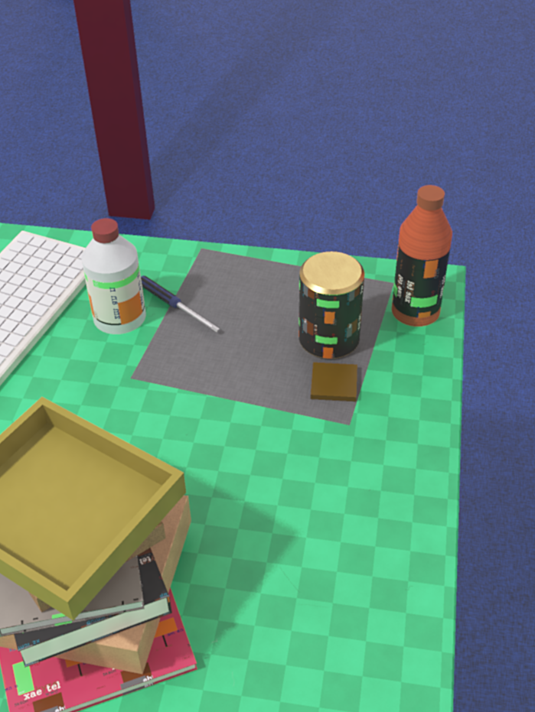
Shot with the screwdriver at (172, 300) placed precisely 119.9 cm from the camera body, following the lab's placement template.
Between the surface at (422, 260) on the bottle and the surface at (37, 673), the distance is 60.5 cm.
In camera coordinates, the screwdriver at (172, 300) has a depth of 119.9 cm.
